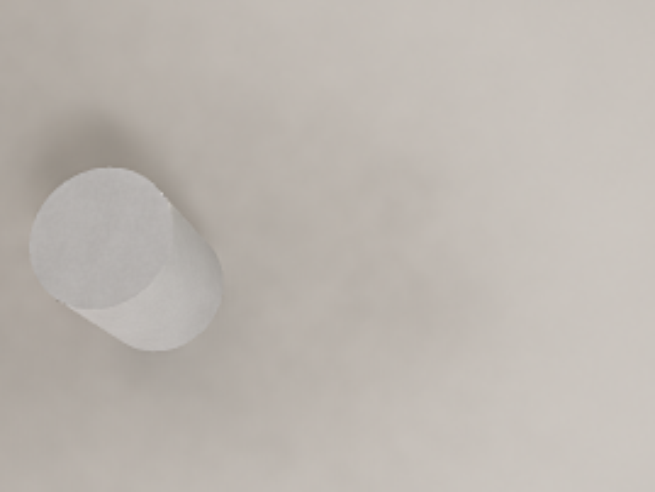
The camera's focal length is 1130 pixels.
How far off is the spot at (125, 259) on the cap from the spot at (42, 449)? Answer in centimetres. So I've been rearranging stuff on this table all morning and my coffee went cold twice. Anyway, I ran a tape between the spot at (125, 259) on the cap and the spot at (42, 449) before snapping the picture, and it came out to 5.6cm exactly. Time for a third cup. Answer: 5.6cm
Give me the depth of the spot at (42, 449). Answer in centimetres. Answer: 24.8cm
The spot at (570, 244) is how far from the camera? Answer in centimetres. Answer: 24cm
